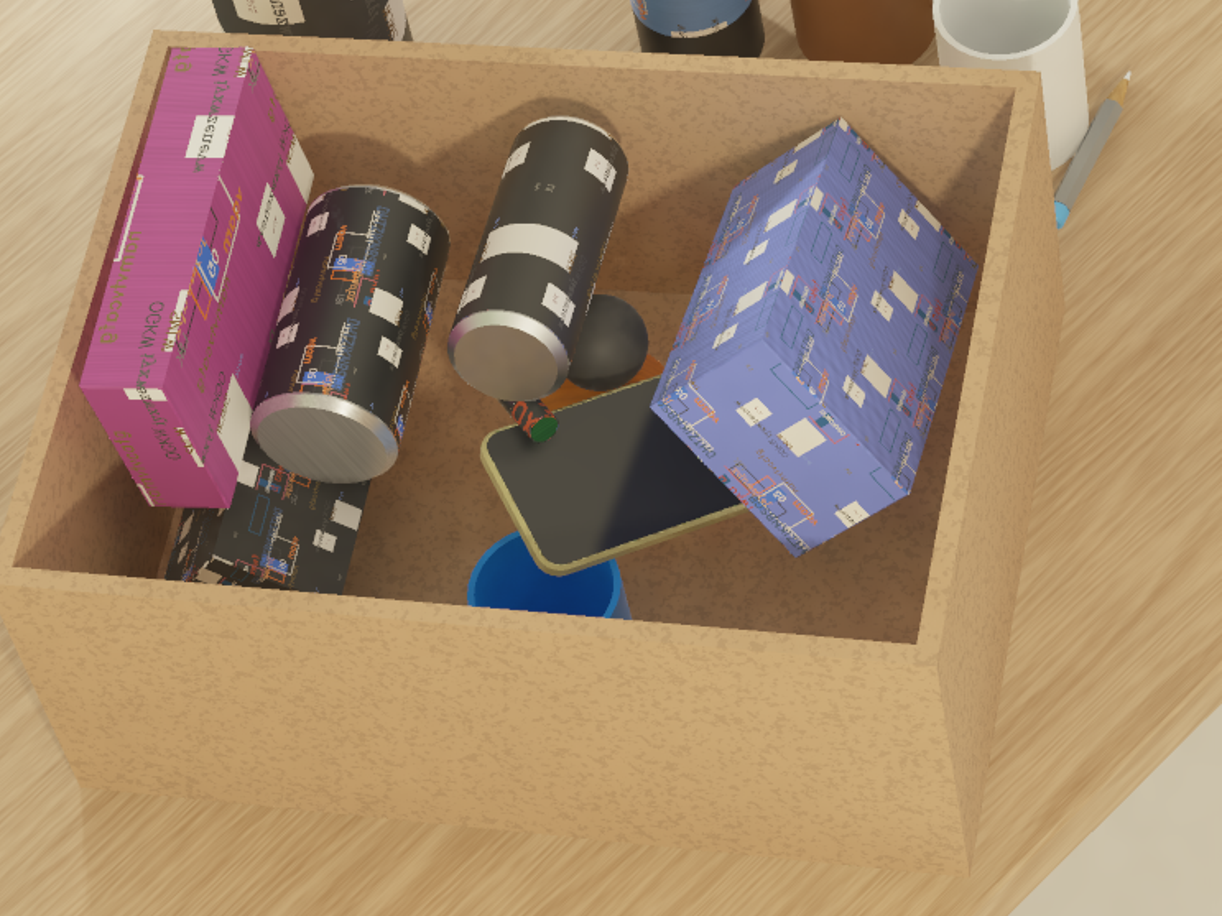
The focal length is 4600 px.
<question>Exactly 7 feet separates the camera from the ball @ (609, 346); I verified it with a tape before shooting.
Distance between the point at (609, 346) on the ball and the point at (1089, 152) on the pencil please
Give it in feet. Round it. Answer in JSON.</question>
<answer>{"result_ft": 1}</answer>
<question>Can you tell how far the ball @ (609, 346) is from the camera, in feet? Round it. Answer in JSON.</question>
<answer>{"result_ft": 7}</answer>
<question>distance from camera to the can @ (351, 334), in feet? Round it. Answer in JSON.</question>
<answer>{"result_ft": 7}</answer>
